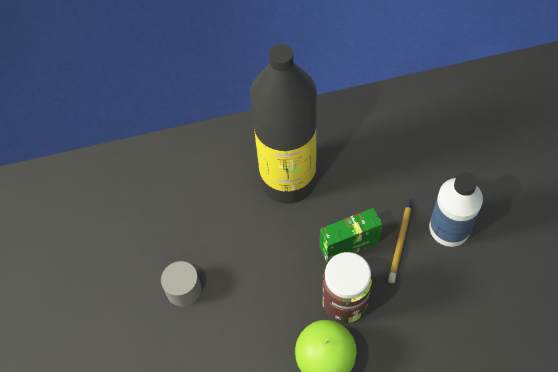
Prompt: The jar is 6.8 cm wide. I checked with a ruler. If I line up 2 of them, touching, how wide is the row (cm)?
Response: 13.6 cm

